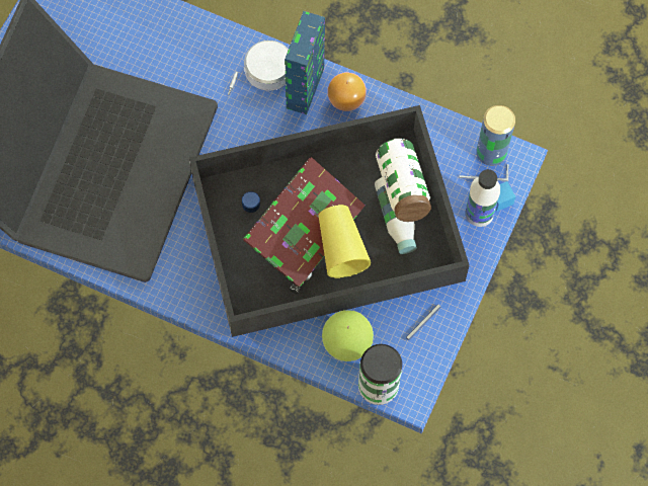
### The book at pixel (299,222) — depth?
269 cm

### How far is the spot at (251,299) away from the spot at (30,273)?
100 cm

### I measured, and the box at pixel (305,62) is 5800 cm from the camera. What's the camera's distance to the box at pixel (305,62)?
5800 cm can't be right. It looks like about 268 cm.

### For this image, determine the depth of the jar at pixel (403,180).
267 cm

